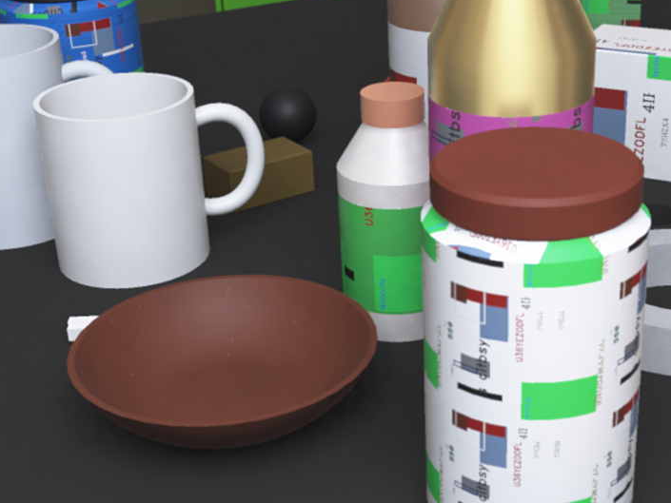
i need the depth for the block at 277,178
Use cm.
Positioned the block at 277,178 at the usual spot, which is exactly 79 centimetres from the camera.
79

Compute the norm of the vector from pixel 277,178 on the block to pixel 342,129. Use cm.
14.2

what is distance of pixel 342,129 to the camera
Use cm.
91.8

